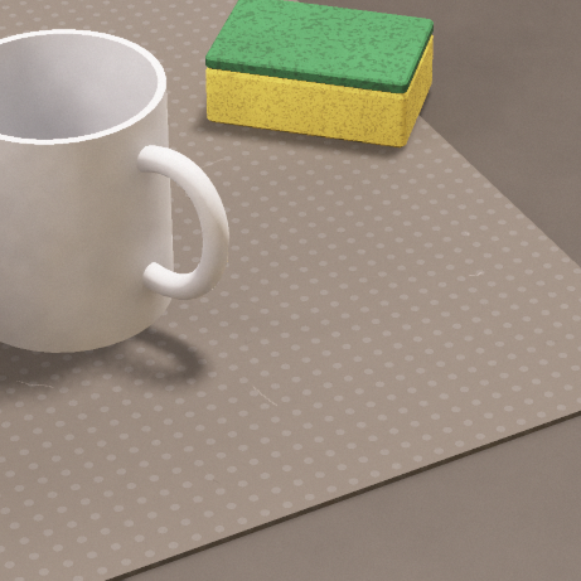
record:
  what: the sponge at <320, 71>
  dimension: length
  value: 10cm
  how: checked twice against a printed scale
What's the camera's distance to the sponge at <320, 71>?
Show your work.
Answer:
Real span: about 10.0 cm, as given
Opposite edges: (205, 56), (430, 85)
Apparent span = sqrt((430 - 205)^2 + (85 - 56)^2) = 227 px
Focal length: about 2410 px
Distance = focal length * real span / apparent span = 2410 * 10.0 / 227 = 106.2 cm
